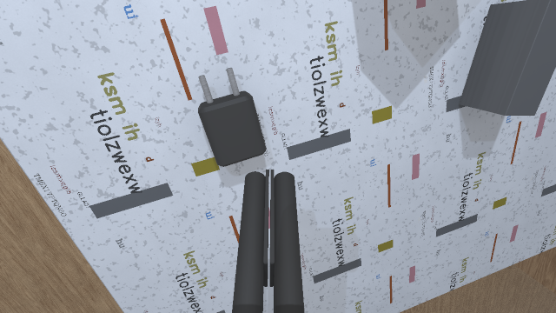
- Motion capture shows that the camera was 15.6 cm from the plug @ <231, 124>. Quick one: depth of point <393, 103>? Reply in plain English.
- 20.3 cm from the camera.
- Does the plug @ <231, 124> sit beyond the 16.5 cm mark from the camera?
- No
